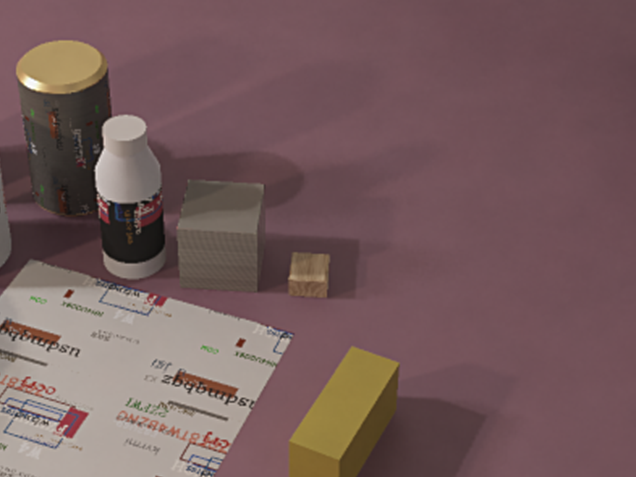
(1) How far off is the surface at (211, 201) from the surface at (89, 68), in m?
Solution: 0.131 metres
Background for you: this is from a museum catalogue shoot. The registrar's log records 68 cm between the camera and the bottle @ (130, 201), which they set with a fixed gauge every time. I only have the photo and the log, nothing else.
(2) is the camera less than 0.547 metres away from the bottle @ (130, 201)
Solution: nope
